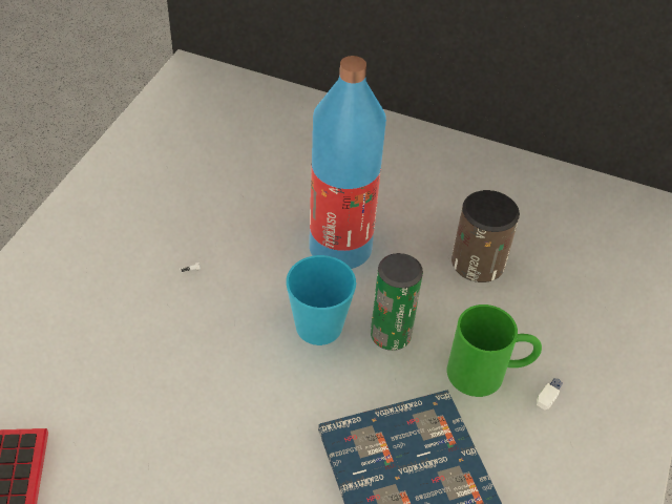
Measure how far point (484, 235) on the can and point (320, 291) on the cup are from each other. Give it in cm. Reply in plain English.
Somewhere around 22.1 cm.
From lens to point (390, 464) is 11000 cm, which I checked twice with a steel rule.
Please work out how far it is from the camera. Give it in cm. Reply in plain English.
About 102.8 cm, going by the photo. Is 11000 cm a typo?
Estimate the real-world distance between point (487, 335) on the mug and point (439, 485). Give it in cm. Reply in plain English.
About 20.6 cm apart.
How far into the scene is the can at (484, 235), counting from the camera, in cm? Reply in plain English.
About 115.6 cm.
